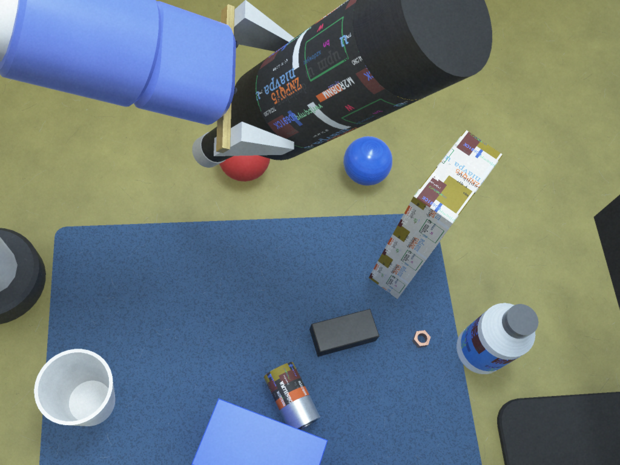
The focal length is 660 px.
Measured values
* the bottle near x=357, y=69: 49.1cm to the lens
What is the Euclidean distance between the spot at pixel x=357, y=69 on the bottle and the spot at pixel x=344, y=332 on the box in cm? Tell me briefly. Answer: 44.1cm
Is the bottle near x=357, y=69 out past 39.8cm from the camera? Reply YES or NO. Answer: YES
